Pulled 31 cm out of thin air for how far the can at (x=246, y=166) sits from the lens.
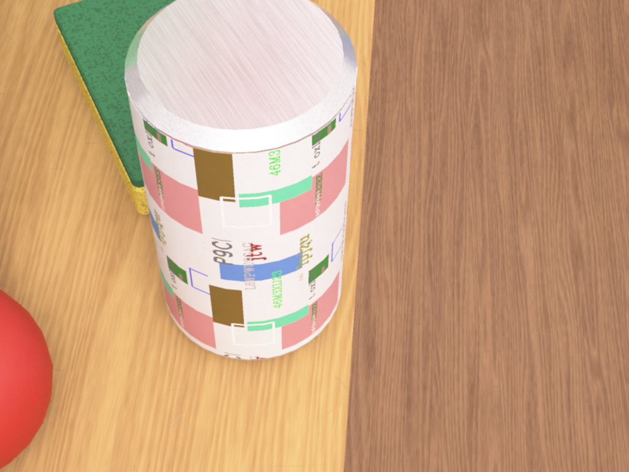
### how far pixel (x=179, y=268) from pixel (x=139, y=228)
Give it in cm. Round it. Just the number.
8

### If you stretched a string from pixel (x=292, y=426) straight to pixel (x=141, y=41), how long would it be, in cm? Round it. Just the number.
14

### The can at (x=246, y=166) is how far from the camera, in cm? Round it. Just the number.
28

